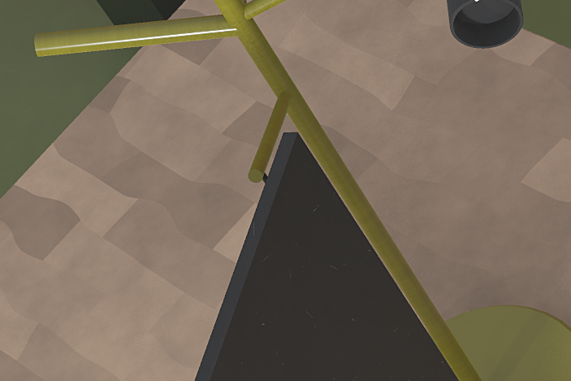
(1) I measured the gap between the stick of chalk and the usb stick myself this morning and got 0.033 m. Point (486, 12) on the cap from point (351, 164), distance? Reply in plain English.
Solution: Close to 0.473 m.
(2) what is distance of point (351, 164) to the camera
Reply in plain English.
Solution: 1.483 m.
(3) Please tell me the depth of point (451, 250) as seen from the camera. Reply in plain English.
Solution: Depth: 1.391 m.
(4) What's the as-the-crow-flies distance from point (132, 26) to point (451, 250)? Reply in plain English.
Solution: It comes to 0.457 m.
